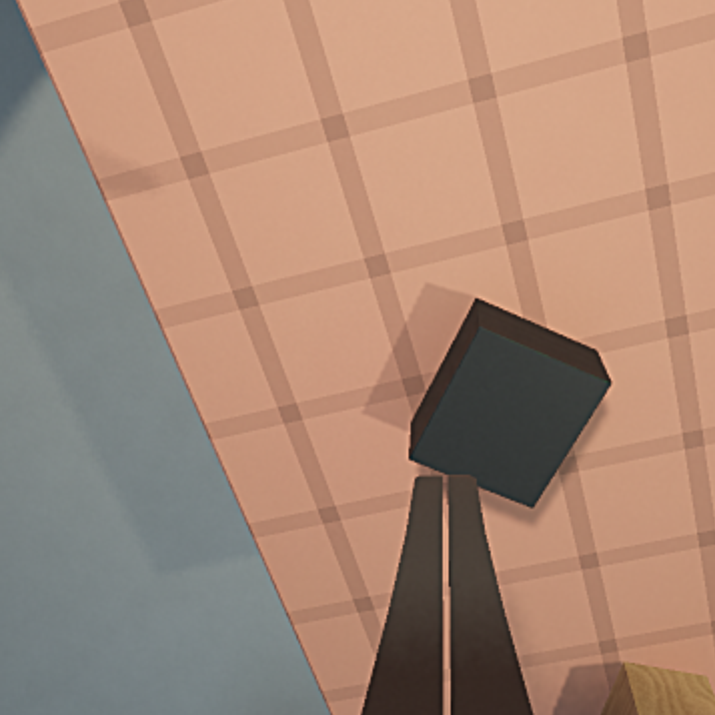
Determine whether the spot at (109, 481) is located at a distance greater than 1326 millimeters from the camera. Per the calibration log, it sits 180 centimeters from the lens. Yes
